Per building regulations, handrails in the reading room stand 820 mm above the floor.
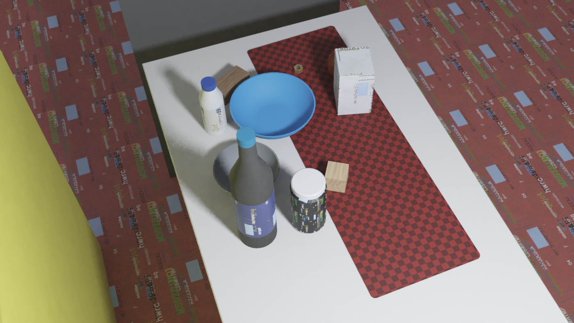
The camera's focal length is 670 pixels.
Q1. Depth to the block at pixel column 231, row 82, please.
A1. Its depth is about 1497 mm.

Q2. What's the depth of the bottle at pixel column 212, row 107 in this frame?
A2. Its depth is about 1380 mm.

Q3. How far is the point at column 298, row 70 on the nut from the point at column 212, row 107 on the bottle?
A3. I'd say 262 mm.

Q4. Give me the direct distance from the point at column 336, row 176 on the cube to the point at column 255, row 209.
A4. Estimated: 223 mm.

